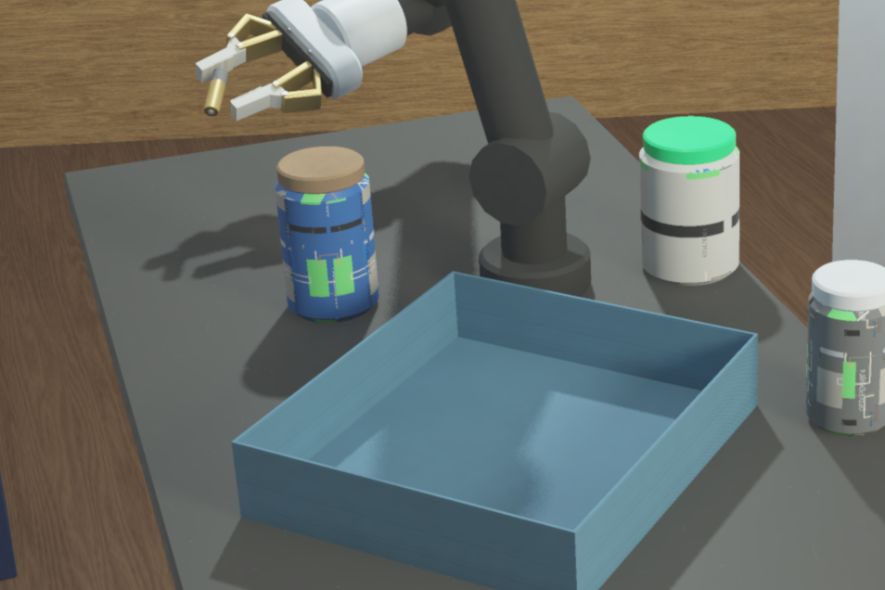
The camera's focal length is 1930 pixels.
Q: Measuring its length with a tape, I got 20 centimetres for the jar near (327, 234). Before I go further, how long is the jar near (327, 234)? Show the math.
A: Real size = 20.0 cm (given)
Answer: 20.0 cm
